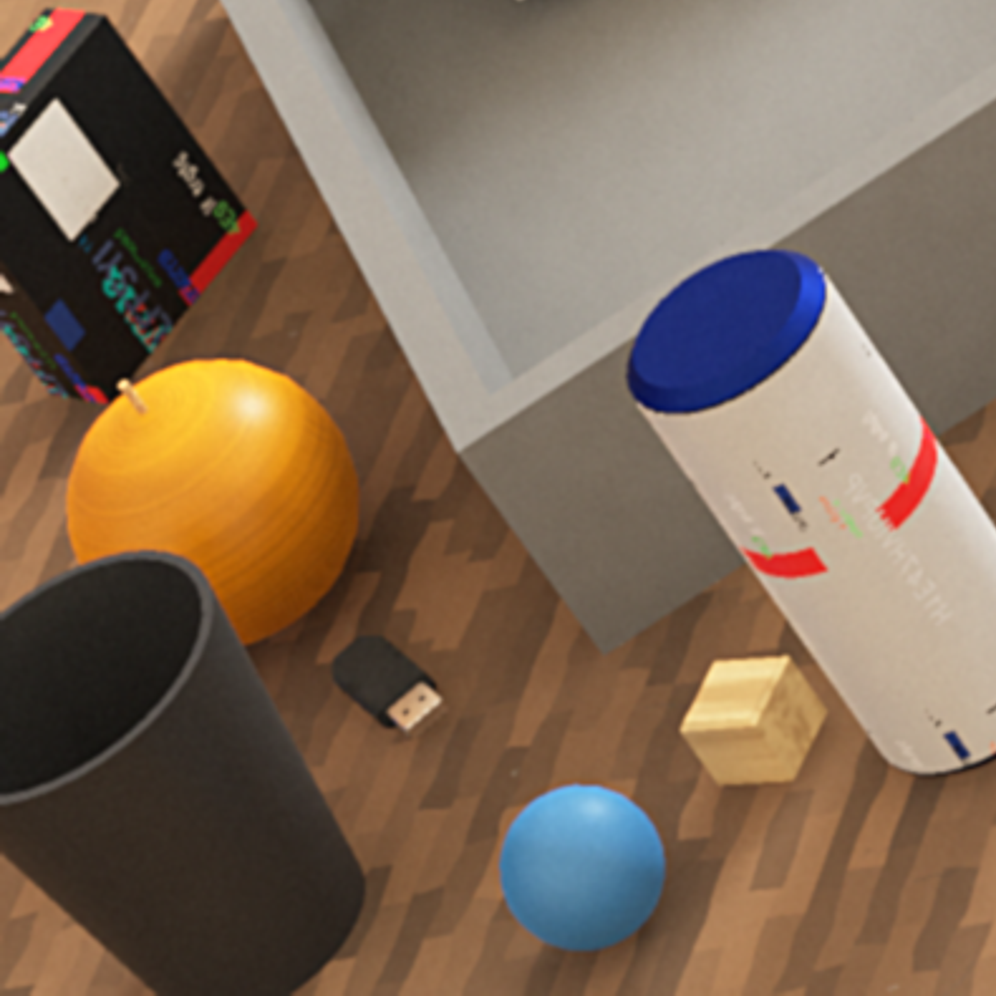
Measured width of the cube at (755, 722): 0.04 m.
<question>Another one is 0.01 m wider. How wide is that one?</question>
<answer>0.05 m.</answer>
